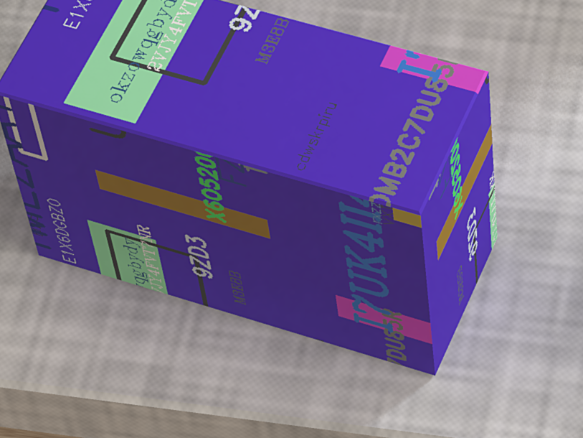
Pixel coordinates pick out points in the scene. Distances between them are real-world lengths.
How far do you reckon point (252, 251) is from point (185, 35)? 7.1 cm
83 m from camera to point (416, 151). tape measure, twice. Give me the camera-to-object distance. It looks closer to 82.9 cm, so I'd double-check that 83 m.
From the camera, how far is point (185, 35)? 86.4 cm
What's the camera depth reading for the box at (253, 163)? 83.2 cm
